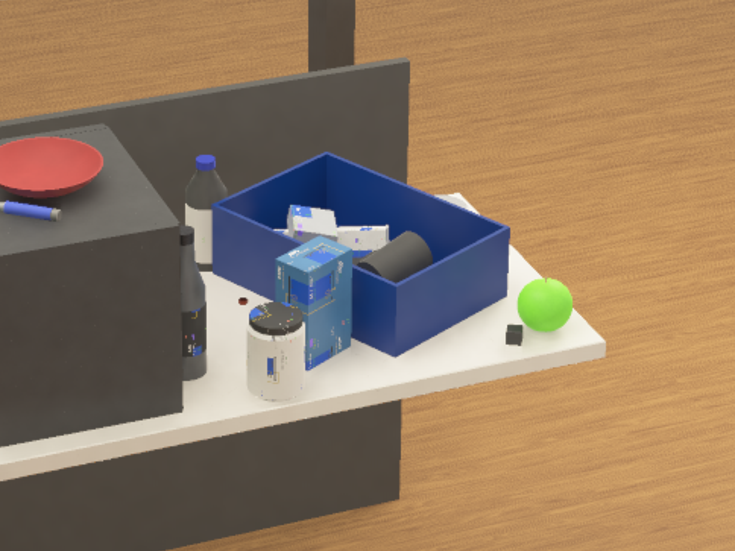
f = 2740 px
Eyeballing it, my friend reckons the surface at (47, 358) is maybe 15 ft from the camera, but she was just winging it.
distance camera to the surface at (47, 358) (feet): 12
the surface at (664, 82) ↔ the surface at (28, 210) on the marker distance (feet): 11
